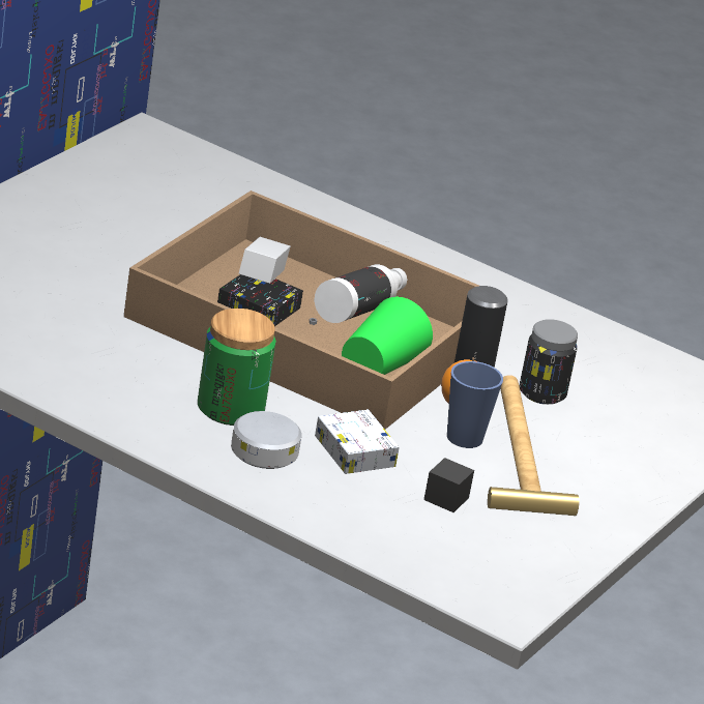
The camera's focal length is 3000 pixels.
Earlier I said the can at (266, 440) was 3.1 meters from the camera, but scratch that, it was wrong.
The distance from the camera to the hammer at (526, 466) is 3.7 meters.
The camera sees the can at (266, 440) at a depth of 3.7 meters.
